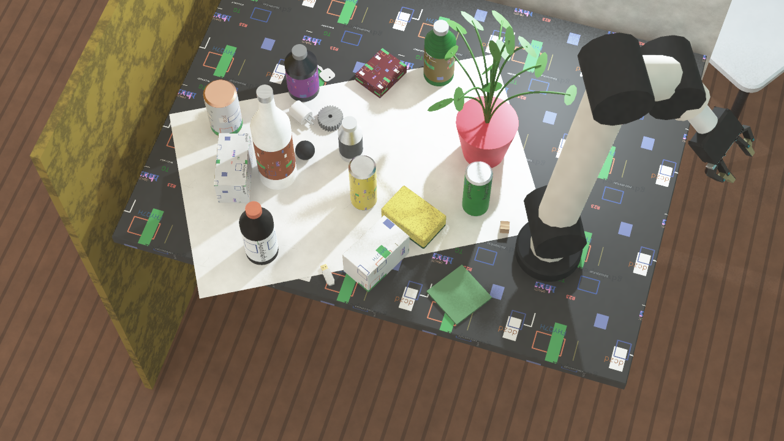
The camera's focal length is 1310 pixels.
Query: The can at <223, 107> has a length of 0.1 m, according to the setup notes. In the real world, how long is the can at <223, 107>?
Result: 0.1 m
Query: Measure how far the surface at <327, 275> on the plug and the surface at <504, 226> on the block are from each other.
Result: 0.3 m
